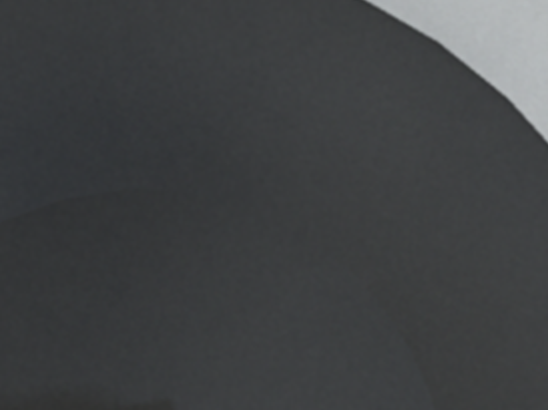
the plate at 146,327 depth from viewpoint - 6.6 inches
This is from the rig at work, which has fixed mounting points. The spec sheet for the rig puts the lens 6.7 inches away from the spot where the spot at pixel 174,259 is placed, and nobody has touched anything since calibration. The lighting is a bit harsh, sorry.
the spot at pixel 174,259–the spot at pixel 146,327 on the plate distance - 0.5 inches
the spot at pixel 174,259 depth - 6.7 inches
